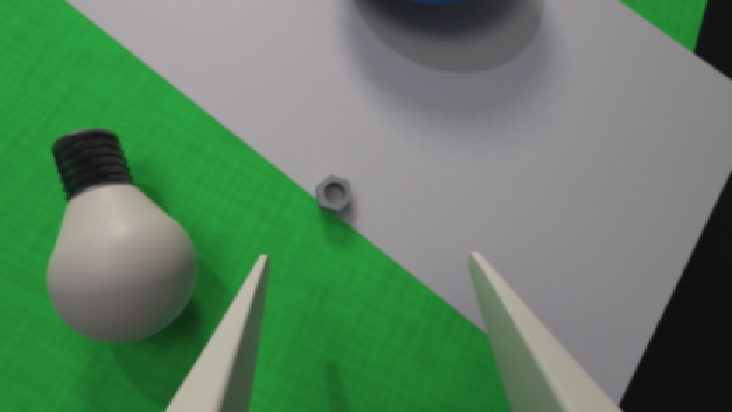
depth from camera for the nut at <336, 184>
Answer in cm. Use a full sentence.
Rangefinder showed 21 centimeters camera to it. The z-distance from the camera to the nut at <336, 184> is 21 centimeters.
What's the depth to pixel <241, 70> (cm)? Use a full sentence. Relative to the camera, pixel <241, 70> sits at a depth of 22 centimeters.
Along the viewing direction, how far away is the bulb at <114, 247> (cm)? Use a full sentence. Seen from the camera, the bulb at <114, 247> lies at a depth of 14 centimeters.
